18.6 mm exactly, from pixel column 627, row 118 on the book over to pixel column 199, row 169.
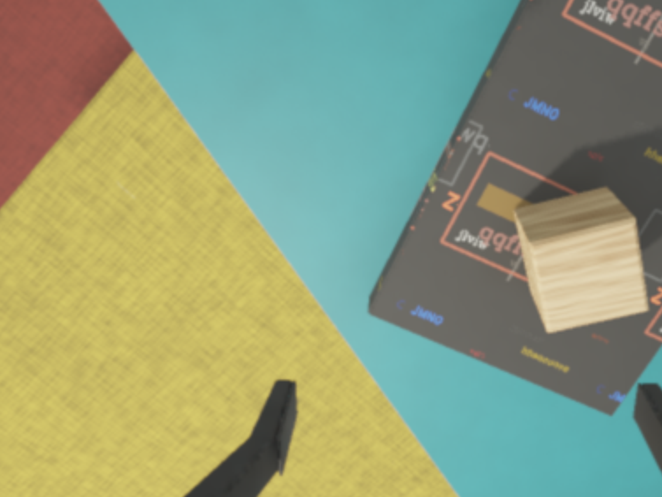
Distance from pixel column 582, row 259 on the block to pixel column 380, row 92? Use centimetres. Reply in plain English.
That's roughly 11 centimeters.
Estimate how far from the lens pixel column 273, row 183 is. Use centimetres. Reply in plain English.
Close to 30.9 centimeters.
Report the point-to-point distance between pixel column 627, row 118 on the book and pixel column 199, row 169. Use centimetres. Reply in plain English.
18.6 mm can't be right. It looks like about 18.6 centimeters.
